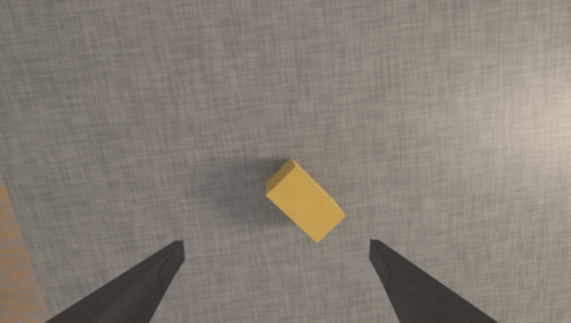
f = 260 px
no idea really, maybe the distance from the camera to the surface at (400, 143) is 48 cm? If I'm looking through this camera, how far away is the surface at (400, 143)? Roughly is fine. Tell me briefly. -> About 32 cm from the camera.
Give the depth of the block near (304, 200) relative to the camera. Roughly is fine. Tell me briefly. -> Close to 27 cm.
